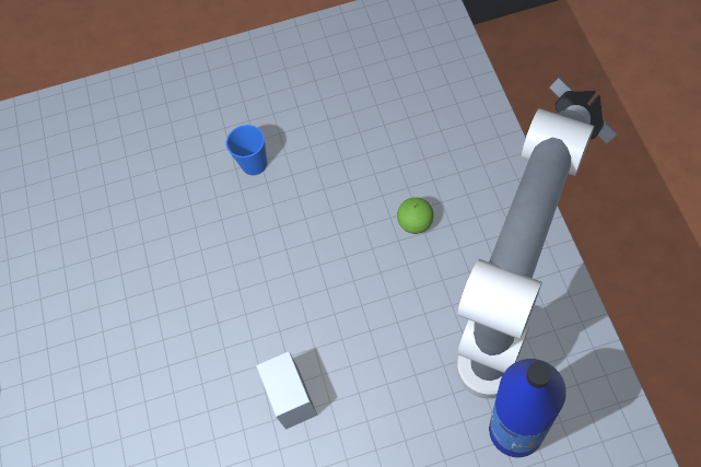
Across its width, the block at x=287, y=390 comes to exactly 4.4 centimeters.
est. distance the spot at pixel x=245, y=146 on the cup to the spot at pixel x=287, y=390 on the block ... 38.1 centimeters
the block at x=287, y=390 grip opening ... 4.4 centimeters
